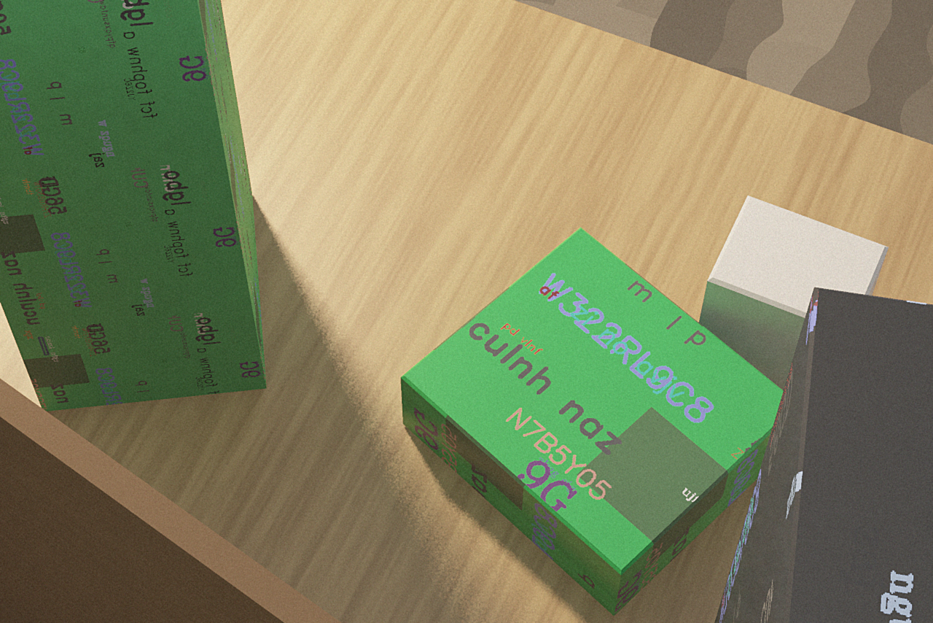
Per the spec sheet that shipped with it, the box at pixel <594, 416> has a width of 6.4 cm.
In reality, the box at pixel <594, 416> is 6.4 cm wide.
